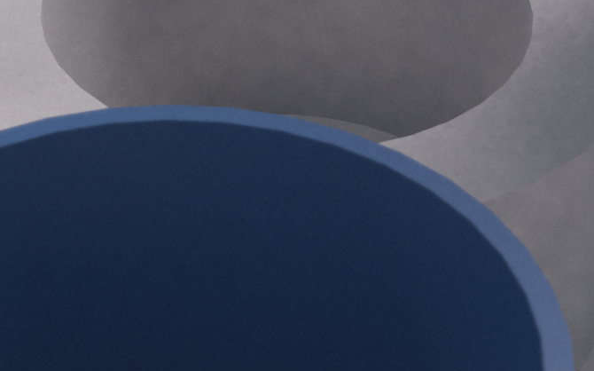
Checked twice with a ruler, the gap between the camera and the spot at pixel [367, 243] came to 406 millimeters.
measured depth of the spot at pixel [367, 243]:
406 millimeters.
